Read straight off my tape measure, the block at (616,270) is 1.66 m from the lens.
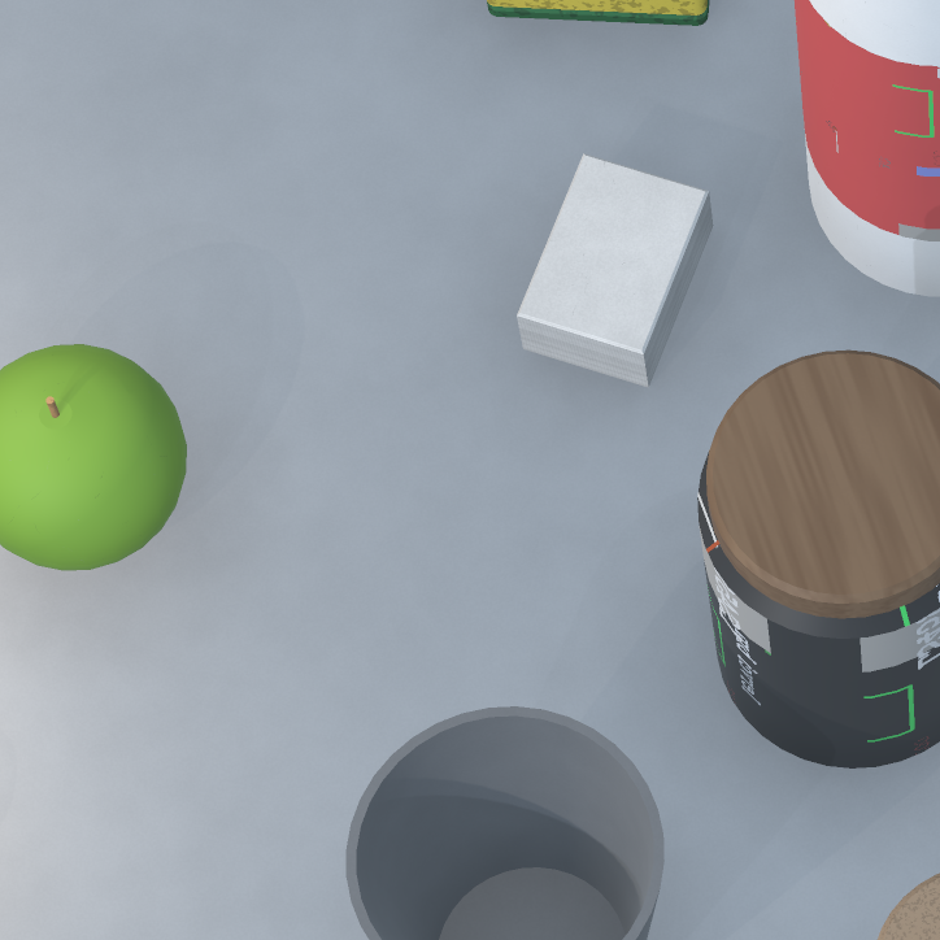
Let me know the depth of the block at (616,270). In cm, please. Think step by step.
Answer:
Distance from the camera ≈ 166.0 cm (as stated)
So the depth is 166.0 cm.
